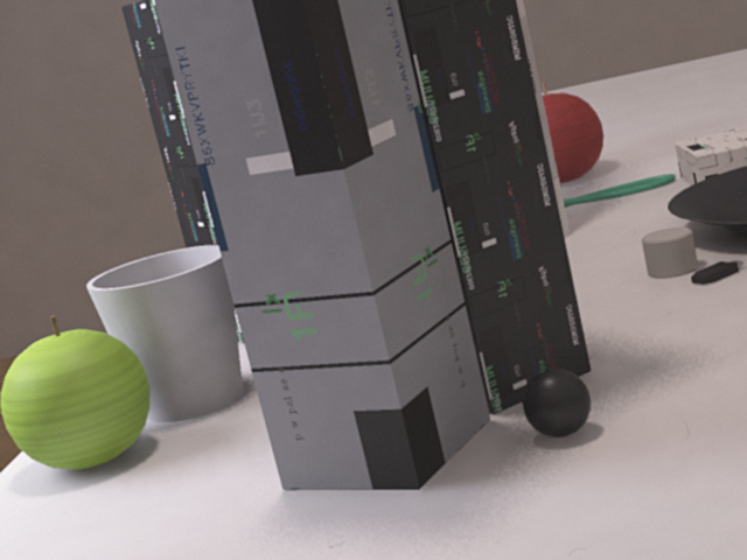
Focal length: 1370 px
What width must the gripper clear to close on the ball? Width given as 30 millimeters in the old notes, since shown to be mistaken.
28 millimeters

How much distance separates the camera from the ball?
560 millimeters

